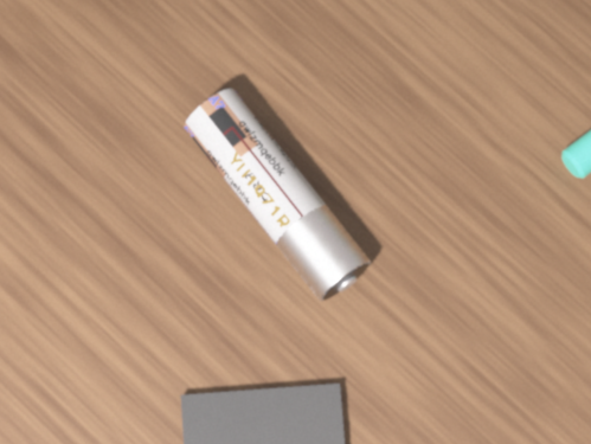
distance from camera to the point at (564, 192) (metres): 0.526
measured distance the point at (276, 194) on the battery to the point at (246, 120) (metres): 0.024
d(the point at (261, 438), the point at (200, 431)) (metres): 0.017
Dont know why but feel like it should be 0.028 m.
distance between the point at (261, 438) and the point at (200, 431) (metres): 0.017
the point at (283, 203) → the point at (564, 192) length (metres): 0.084
